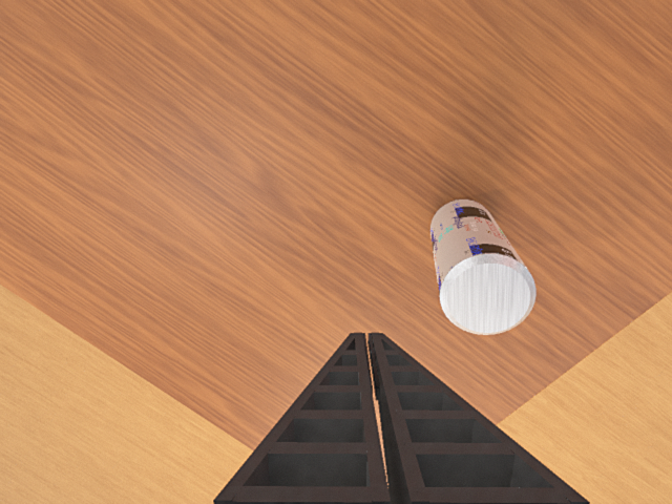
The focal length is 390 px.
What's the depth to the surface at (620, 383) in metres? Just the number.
1.34
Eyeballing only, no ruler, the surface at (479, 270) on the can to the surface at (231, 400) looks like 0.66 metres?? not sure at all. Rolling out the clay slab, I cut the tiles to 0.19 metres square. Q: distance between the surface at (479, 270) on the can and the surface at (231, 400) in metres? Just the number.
0.37
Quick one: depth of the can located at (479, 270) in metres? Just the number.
0.22
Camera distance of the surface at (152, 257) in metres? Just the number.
0.42
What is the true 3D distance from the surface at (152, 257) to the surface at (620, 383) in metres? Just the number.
1.56
